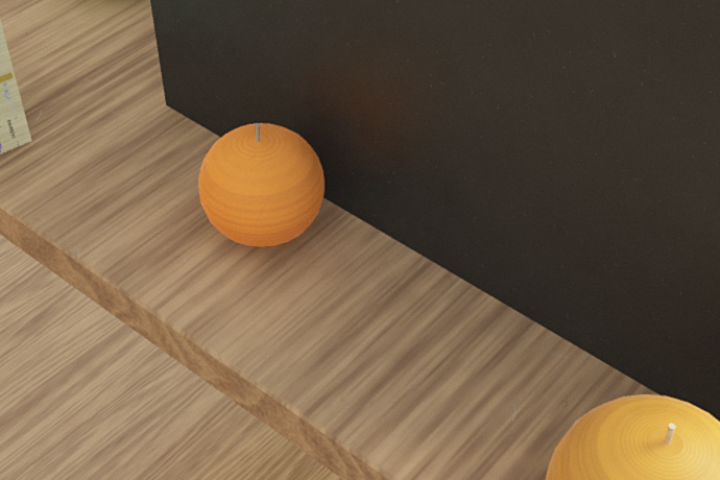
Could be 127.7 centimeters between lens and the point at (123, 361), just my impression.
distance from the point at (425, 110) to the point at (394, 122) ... 2.5 centimeters
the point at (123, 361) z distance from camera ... 143 centimeters
